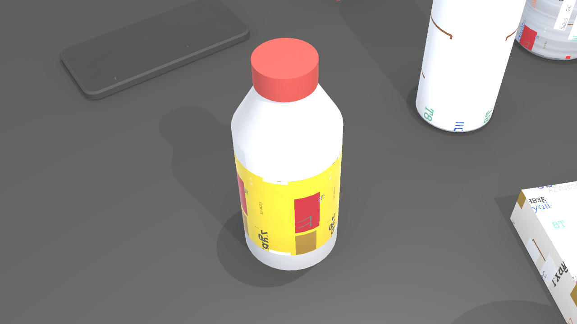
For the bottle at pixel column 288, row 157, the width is 0.052 m.
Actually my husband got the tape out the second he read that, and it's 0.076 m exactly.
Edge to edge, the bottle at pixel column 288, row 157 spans 0.076 m.
